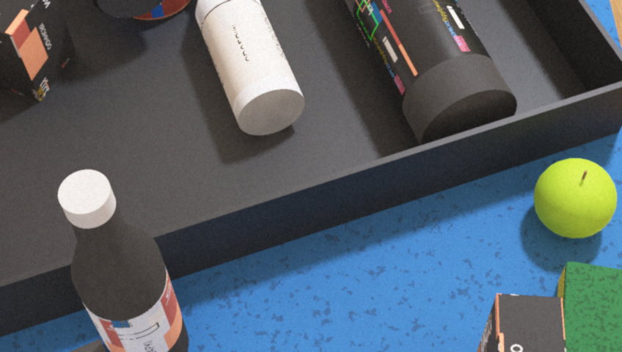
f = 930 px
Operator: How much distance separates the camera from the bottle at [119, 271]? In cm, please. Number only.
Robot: 58.2
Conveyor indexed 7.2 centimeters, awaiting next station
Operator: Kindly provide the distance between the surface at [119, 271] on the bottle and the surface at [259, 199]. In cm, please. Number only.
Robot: 15.9
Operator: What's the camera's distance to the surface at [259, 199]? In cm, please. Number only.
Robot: 71.3
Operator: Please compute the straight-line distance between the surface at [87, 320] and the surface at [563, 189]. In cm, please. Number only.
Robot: 39.3
